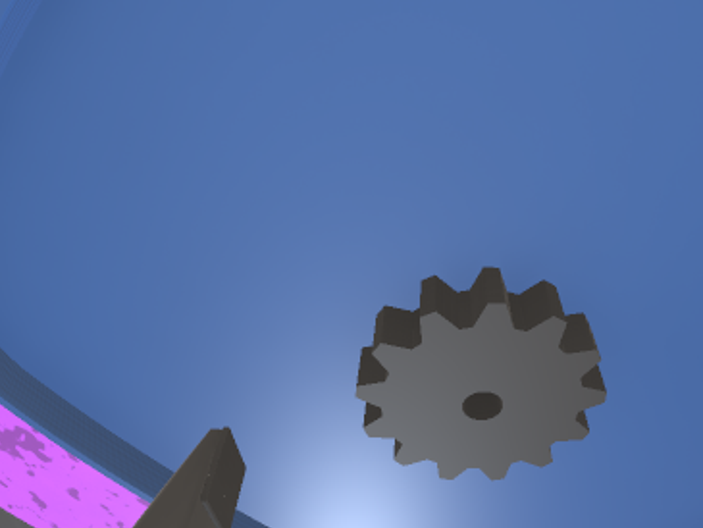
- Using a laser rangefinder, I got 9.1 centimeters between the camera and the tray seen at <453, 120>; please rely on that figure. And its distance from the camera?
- Depth: 9.1 centimeters.
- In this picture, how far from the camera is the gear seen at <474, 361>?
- 10.2 centimeters.
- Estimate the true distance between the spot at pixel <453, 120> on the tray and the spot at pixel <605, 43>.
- 2.8 centimeters
